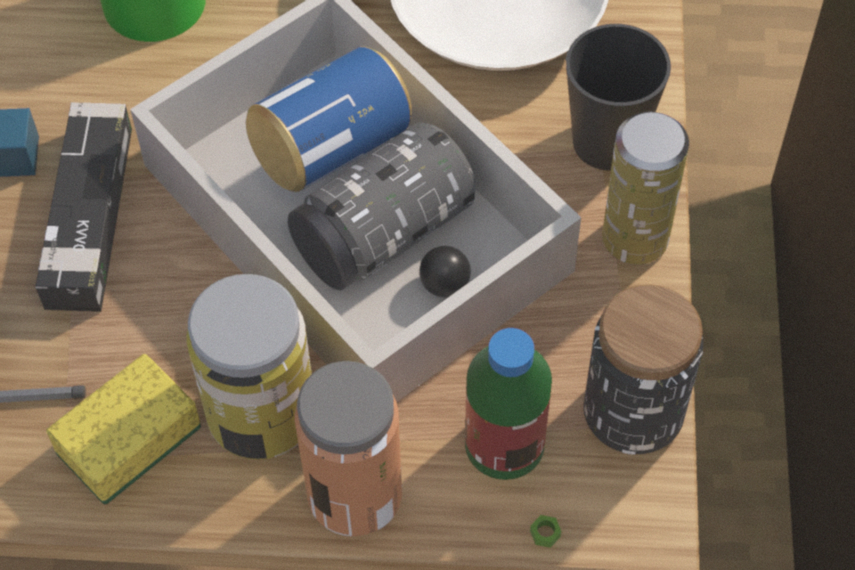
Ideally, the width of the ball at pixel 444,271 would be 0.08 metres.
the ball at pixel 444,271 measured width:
0.04 metres.
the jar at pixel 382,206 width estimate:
0.08 metres.
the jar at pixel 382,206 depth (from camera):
1.25 metres.
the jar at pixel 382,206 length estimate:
0.15 metres.
